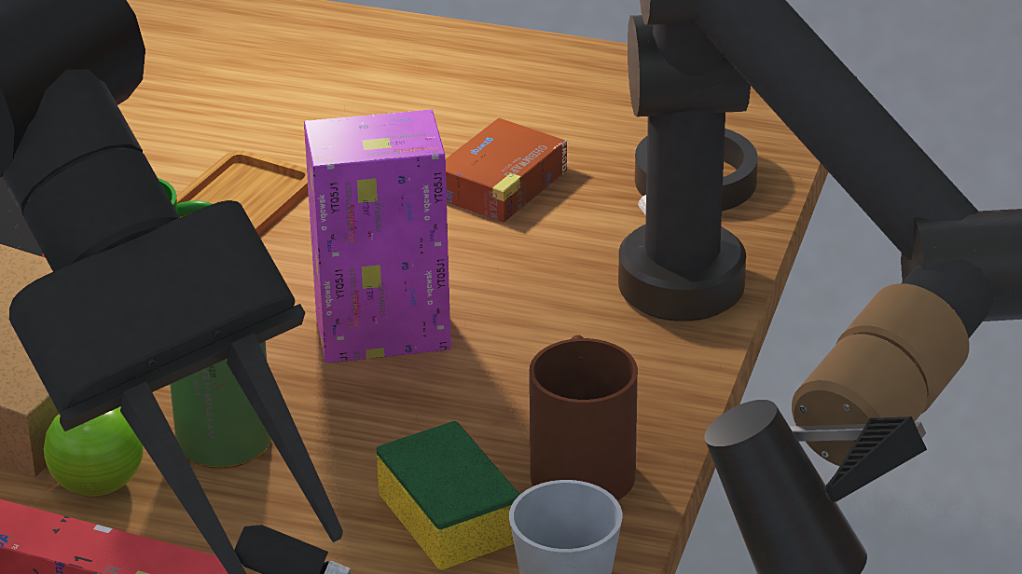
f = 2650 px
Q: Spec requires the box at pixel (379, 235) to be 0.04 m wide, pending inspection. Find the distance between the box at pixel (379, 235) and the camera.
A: 1.86 m
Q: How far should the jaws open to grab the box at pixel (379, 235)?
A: 0.09 m
